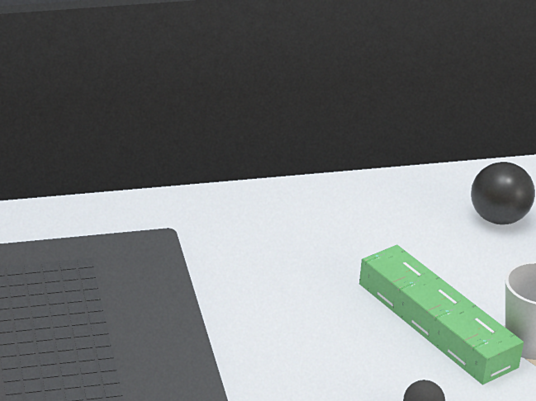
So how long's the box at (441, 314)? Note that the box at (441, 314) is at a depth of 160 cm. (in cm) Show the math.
Depth = 160.0 cm (given)
Opposite edges: (366, 257), (512, 370)
Apparent size = √((512 - 366)² + (370 - 257)²) = 185 px
Focal length ≈ 1560 px
Physical size = depth × apparent size / focal length = 160.0 × 185 / 1560 = 19.0 cm
